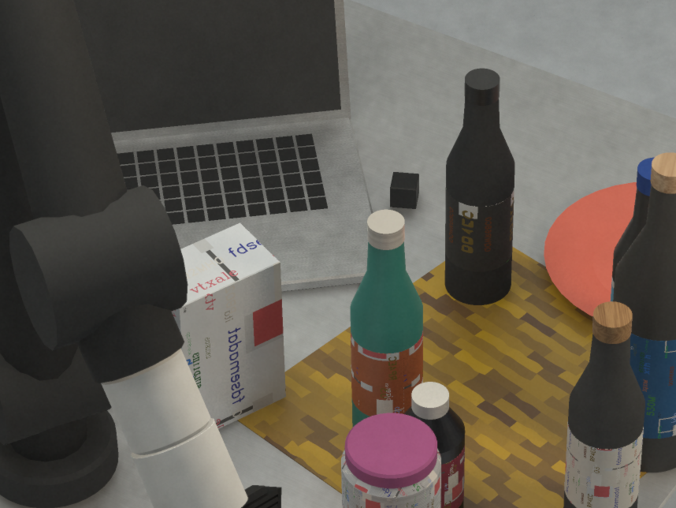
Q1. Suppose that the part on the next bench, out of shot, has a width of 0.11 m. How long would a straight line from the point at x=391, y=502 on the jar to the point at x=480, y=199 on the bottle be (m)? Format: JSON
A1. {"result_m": 0.36}

